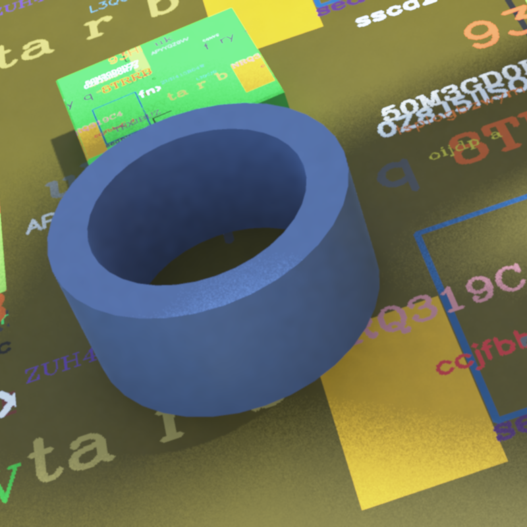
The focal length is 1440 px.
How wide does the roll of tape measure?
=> 10 cm
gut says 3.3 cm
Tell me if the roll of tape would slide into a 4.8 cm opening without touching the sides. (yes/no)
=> No
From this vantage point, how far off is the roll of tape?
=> 44.3 cm
